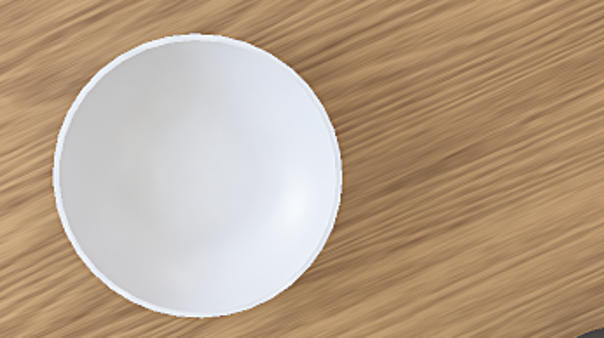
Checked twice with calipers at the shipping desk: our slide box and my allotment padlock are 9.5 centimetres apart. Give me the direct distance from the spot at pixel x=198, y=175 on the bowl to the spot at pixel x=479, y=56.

Approx. 16.7 centimetres

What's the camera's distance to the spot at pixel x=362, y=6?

Approx. 39.8 centimetres

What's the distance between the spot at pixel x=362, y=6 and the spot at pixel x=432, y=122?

Approx. 7.5 centimetres

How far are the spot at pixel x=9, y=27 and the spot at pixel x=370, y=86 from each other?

Approx. 19.7 centimetres

